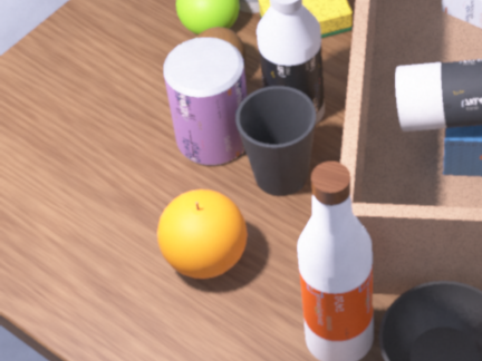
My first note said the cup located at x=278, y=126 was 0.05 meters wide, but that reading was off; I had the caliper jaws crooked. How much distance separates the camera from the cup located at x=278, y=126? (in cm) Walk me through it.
Actual size ≈ 6.3 cm
Endpoints: (242, 140), (311, 140)
Size in the image = 311 − 242 = 69 px
Focal length ≈ 1430 px
Distance from the camera = focal length × actual size ÷ size in the image = 1430 × 6.3 ÷ 69 = 130.6 cm
